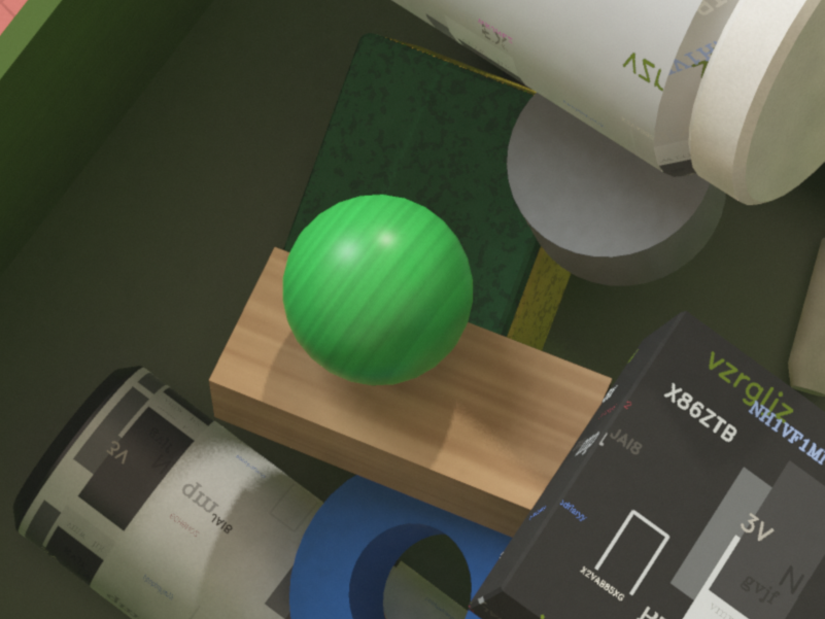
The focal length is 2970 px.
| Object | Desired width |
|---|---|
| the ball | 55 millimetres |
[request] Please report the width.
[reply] Roughly 42 millimetres.
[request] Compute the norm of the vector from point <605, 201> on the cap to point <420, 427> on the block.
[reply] Roughly 69 millimetres.
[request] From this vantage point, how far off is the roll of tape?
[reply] Roughly 710 millimetres.
